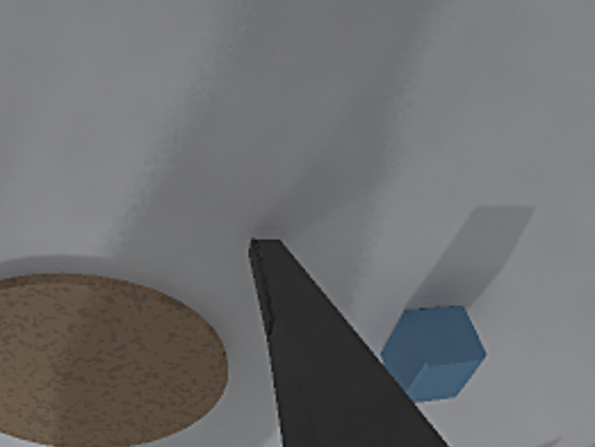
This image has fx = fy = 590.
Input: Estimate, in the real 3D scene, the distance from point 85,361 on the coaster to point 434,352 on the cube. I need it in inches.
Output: 4.3 inches.
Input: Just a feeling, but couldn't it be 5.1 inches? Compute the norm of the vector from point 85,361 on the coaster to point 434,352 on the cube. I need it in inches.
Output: 4.3 inches.
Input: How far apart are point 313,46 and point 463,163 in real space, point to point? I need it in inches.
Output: 2.3 inches.
